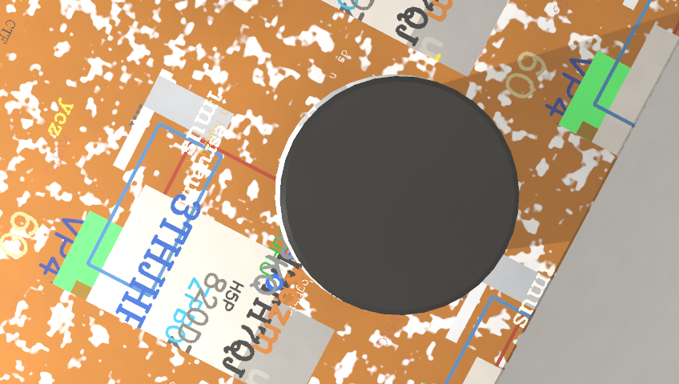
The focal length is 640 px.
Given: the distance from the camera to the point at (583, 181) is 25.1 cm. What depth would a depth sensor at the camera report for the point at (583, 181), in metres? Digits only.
0.251

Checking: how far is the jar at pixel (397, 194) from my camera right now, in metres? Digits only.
0.153

